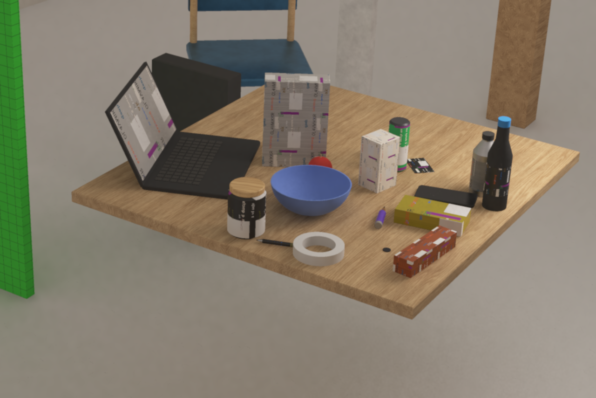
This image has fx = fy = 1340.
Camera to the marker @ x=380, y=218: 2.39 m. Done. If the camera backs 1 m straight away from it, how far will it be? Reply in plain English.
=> That comes to 3.39 m.
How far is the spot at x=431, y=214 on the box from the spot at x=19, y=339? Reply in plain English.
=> I get 1.19 m.
